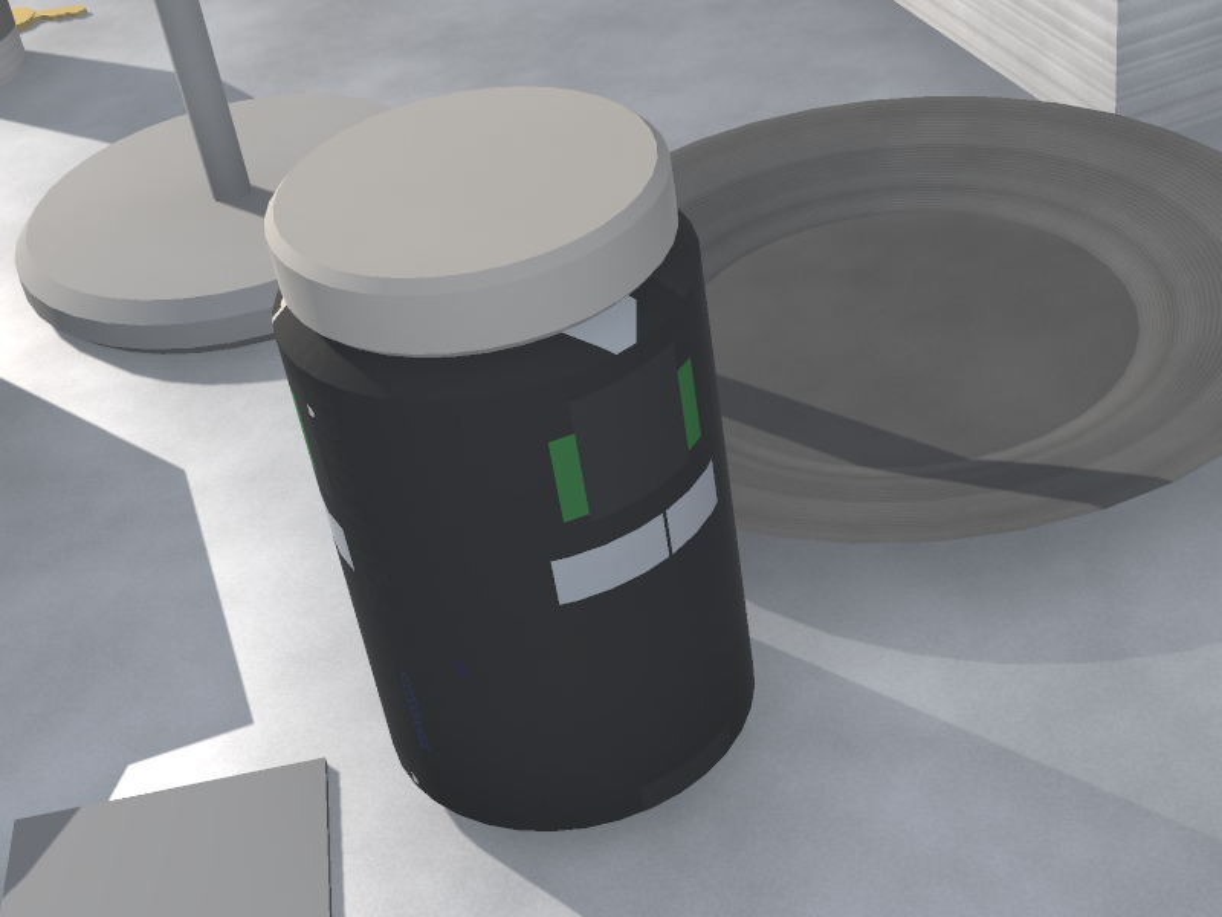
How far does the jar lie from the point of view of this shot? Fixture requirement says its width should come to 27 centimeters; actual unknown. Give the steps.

Real size: about 7.3 cm
Edges: (318, 486), (722, 434)
Size in pixels = sqrt((722 - 318)^2 + (486 - 434)^2) = 407 px
Focal length: about 1900 px
Depth = focal length * real size / size in pixels = 1900 * 7.3 / 407 = 34.1 cm
